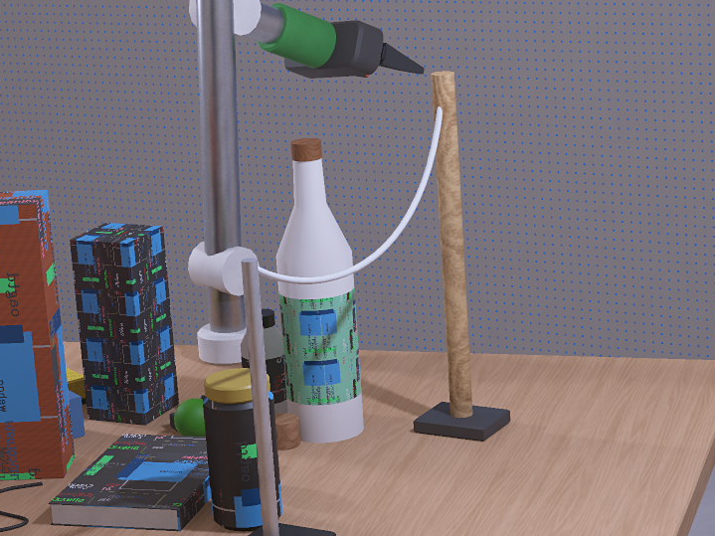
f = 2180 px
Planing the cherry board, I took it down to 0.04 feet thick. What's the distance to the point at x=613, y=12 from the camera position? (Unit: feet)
14.2
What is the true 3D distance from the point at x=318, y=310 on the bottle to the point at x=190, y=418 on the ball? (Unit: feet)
0.6
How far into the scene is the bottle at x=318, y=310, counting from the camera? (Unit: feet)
7
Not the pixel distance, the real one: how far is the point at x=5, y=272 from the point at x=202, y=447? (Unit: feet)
0.8
